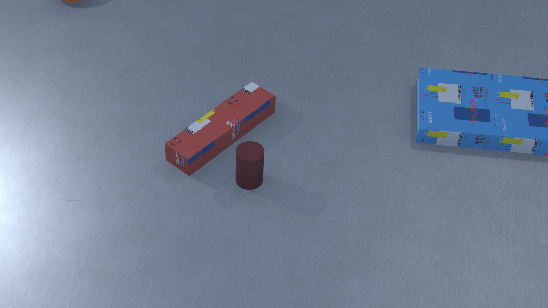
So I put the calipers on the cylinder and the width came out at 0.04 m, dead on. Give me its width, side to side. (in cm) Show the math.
Real size ≈ 4.0 cm, as given
Answer: 4.0 cm
